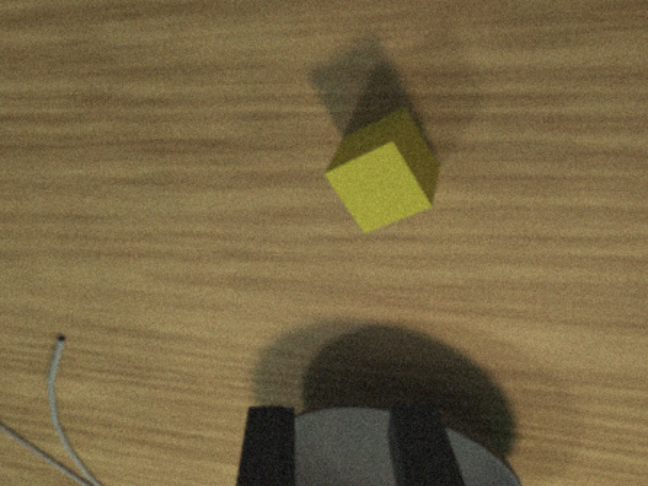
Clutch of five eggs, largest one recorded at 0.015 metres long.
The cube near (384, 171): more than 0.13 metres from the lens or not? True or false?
True
